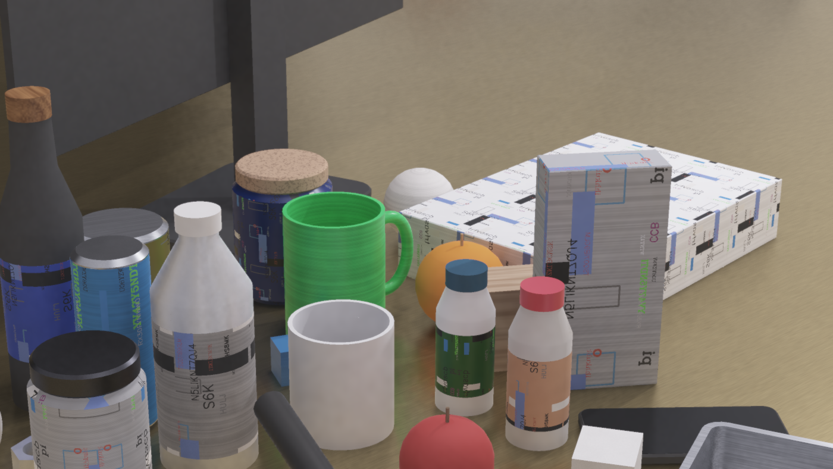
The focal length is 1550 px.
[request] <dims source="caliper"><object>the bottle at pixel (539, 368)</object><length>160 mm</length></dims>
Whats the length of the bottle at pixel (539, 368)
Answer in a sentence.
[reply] The longest visible dimension of the bottle at pixel (539, 368) is 160 mm.
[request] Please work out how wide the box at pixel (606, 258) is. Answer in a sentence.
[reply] The width across the box at pixel (606, 258) works out to 125 mm.
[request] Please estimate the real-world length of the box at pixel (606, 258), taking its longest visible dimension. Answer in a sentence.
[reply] The span of the box at pixel (606, 258) along its longest direction is 235 mm.
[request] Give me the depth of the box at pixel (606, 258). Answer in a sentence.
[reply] The z-distance from the camera to the box at pixel (606, 258) is 1476 mm.
